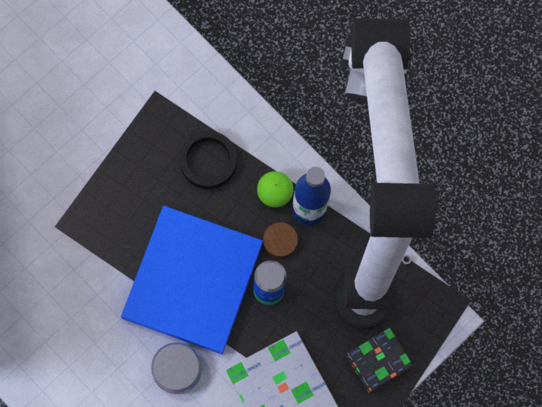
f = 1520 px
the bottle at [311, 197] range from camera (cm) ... 251
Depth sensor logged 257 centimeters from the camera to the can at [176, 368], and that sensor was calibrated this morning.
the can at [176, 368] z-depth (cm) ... 257
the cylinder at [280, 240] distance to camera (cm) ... 264
